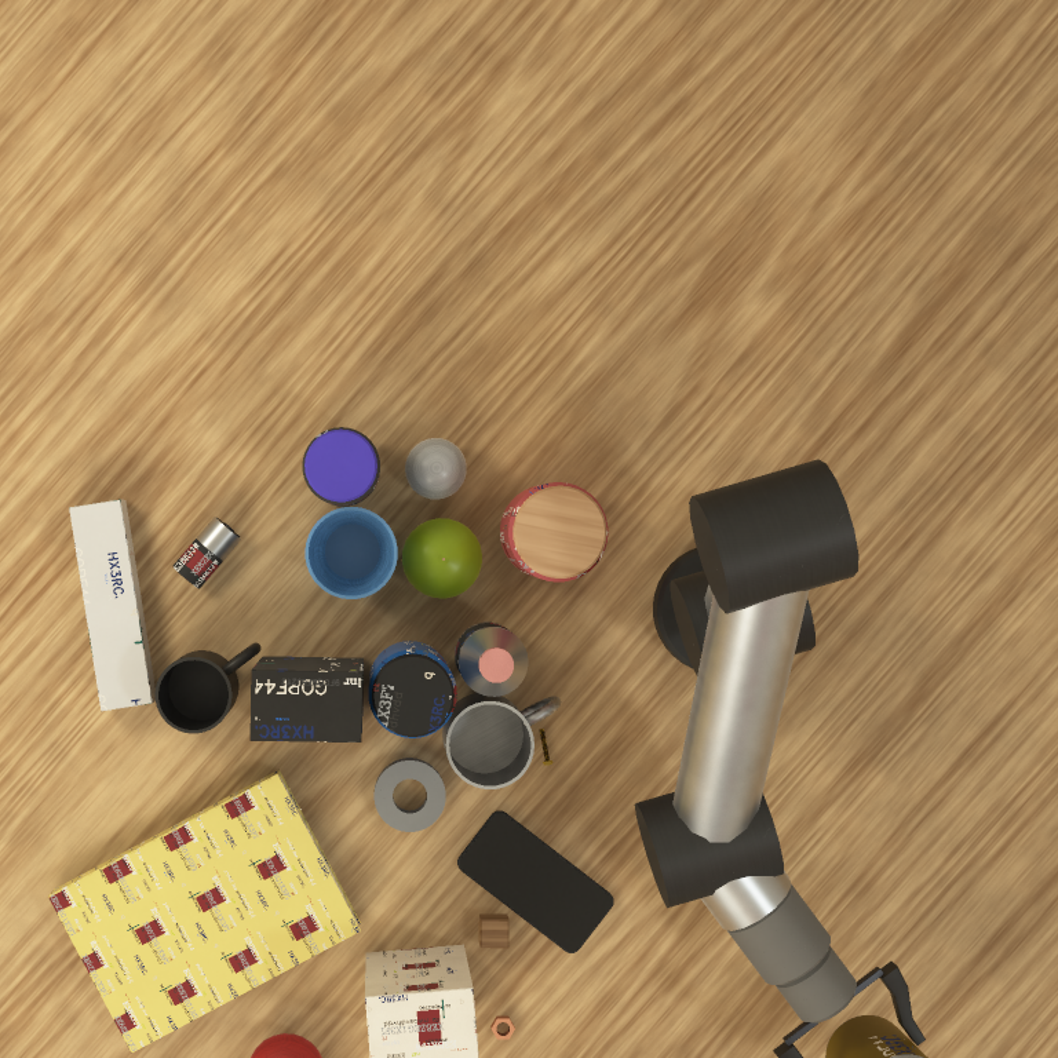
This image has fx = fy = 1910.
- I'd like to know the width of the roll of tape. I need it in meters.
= 0.07
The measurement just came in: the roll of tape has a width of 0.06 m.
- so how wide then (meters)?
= 0.06
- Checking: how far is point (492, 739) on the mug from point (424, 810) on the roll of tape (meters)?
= 0.08
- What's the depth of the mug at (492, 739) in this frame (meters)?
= 1.65
